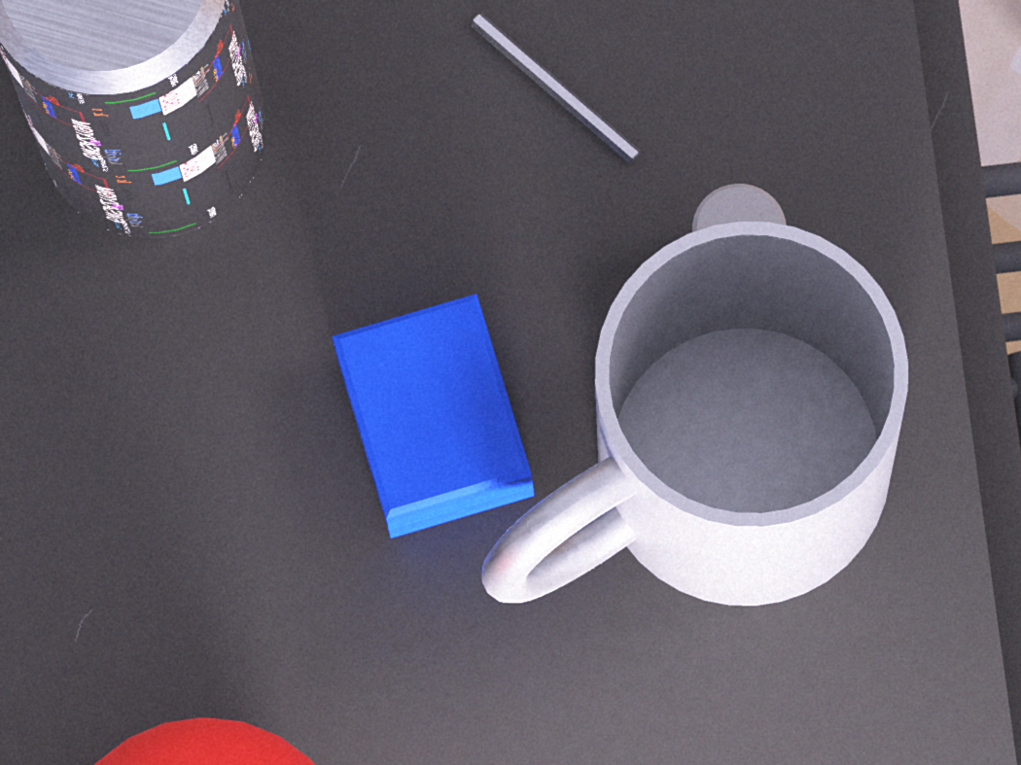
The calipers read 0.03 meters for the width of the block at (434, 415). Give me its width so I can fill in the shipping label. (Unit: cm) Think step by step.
Actual span = 3.0 cm (as stated)
There's nothing to calculate: the width is 3.0 cm.
